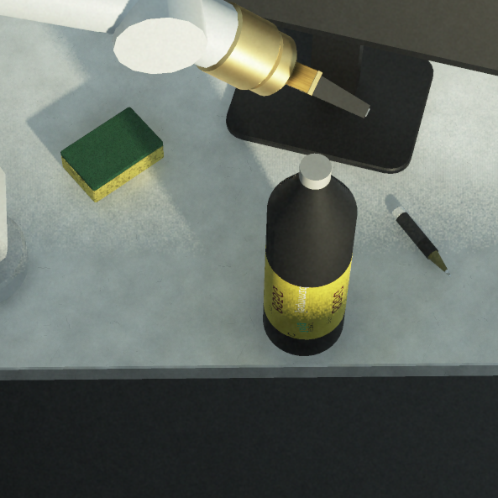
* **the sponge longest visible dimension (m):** 0.1
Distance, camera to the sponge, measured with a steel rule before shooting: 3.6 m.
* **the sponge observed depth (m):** 3.6
